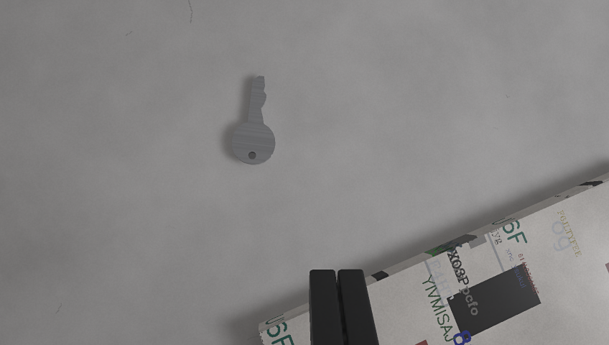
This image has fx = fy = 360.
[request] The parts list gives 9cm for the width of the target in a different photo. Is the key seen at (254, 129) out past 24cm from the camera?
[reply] no
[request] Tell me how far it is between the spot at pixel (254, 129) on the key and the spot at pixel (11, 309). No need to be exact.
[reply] about 14cm
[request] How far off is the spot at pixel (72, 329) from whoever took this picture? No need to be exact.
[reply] about 17cm
